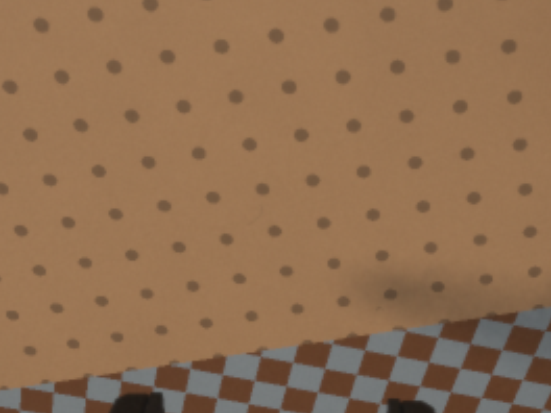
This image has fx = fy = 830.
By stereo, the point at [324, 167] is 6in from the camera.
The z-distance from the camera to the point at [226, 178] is 6in.
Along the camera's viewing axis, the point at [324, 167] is 6in out.
